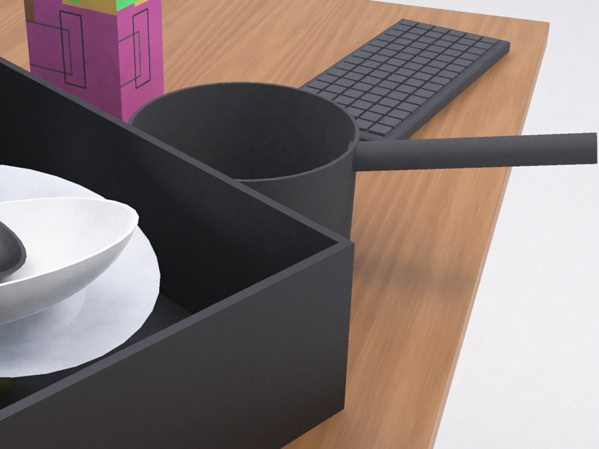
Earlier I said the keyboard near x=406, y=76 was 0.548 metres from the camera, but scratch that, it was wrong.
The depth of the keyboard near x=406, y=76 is 1.134 metres.
